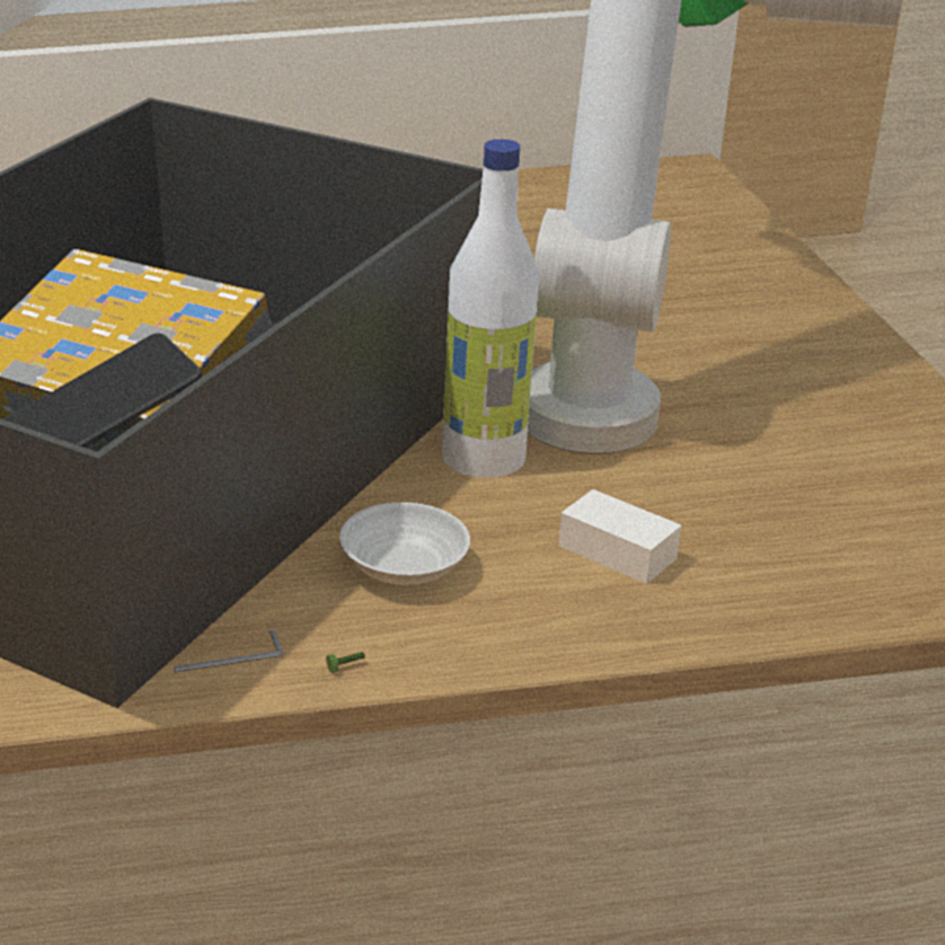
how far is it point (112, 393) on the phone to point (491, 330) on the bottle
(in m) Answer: Straight line: 0.35 m.
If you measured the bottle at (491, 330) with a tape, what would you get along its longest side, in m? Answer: I'd put the bottle at (491, 330) at 0.31 m.
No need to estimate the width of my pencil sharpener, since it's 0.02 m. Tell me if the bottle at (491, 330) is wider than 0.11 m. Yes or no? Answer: no
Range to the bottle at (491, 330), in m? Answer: Close to 1.5 m.
